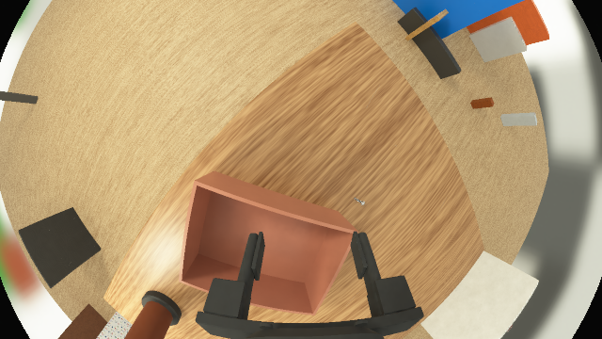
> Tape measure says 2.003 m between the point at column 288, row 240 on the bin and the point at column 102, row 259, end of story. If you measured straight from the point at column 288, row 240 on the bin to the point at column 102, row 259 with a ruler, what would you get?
2.003 m.
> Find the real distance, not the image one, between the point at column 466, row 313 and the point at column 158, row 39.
Roughly 2.576 m.
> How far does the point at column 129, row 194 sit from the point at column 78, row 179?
Roughly 0.676 m.
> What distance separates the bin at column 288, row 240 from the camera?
Roughly 0.288 m.
